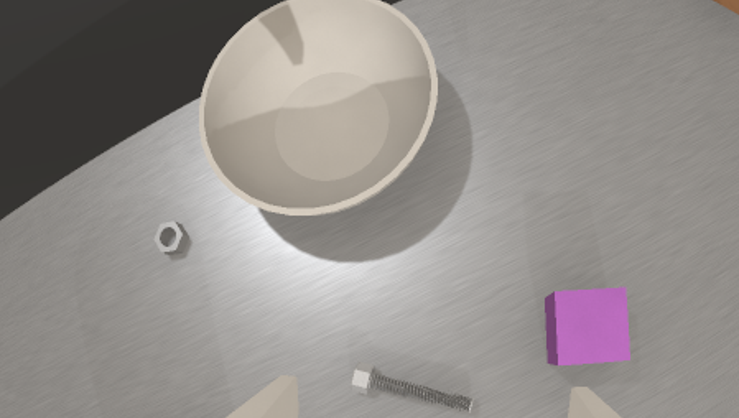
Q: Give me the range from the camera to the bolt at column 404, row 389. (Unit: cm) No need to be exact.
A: 24
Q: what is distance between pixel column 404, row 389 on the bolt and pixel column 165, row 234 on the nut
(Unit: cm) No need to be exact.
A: 15
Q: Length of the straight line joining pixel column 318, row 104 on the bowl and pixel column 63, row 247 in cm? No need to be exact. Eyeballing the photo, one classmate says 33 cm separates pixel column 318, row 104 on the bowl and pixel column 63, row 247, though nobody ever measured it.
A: 18
